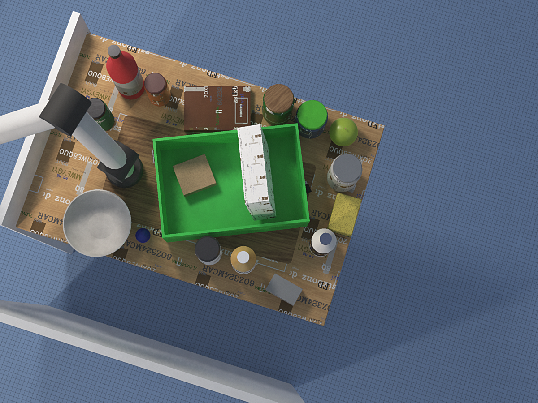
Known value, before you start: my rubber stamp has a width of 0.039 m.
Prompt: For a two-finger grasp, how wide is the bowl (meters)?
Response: 0.2 m wide.

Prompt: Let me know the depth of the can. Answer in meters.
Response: 2.1 m.

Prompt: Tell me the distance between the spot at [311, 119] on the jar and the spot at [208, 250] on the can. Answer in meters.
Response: That's roughly 0.4 m.

